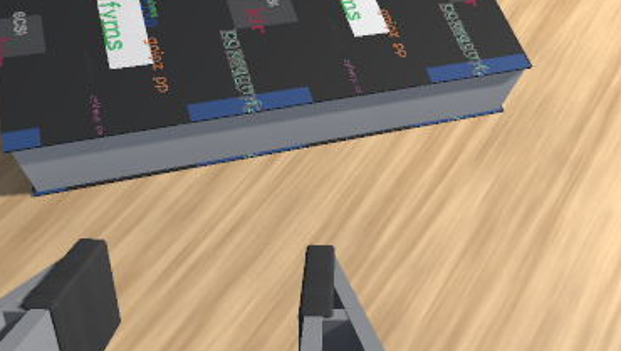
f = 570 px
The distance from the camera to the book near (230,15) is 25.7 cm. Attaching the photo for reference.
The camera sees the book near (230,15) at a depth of 25.7 cm.
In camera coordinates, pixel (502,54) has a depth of 26.2 cm.
